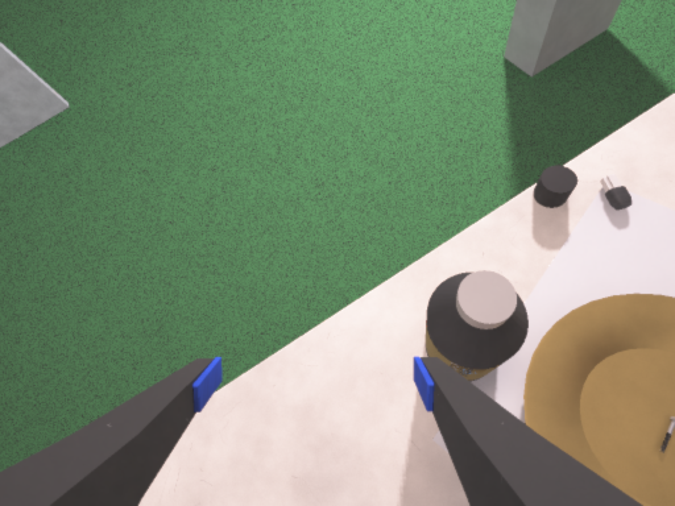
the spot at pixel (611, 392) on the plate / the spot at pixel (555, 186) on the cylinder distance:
0.18m.
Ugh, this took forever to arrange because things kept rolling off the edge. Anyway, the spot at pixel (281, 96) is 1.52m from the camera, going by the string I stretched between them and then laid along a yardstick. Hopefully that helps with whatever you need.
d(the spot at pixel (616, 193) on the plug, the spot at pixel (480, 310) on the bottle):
0.25m.
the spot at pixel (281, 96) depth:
1.52m.
